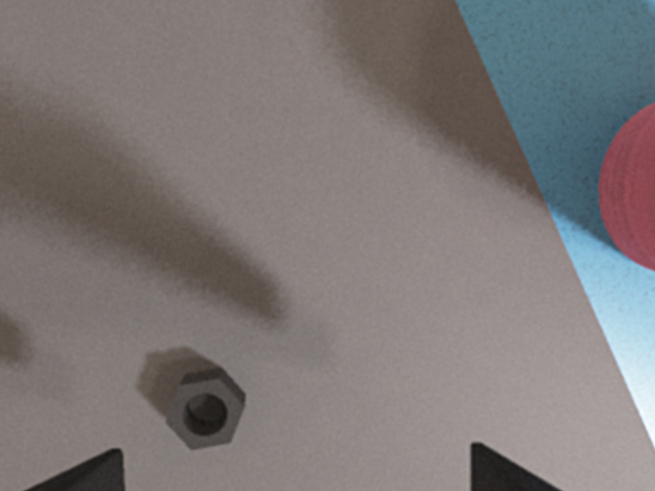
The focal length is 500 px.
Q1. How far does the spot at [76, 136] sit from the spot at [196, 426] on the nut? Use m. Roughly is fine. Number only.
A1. 0.09

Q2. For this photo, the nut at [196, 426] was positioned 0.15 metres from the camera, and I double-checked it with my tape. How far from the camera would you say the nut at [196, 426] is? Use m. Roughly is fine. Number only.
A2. 0.15

